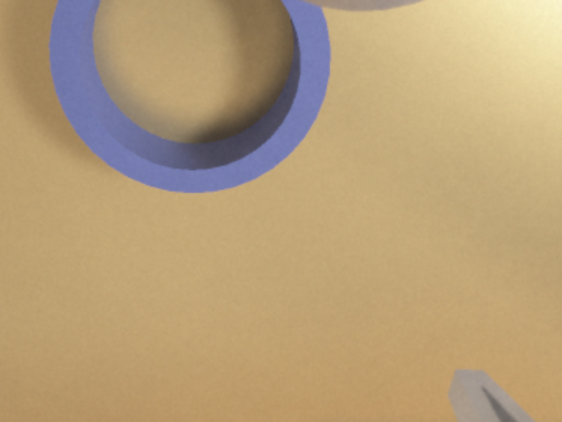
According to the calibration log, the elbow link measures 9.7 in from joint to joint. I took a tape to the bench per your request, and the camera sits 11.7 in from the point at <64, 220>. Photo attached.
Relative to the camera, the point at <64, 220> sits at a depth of 11.7 in.
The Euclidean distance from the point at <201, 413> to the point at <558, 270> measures 9.4 in.
